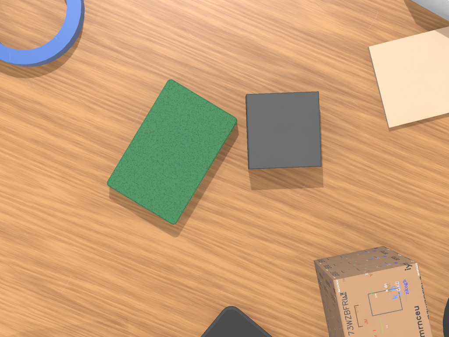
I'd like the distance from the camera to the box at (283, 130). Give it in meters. 0.934
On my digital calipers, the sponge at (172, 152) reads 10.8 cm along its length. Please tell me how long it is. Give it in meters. 0.108
